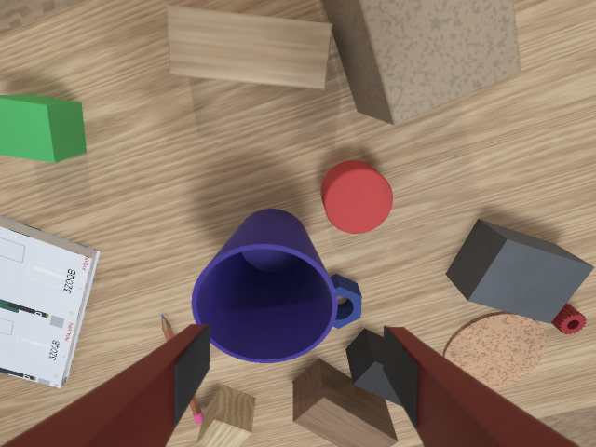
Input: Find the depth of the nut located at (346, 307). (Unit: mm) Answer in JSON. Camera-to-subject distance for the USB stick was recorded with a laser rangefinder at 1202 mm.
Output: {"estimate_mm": 286}
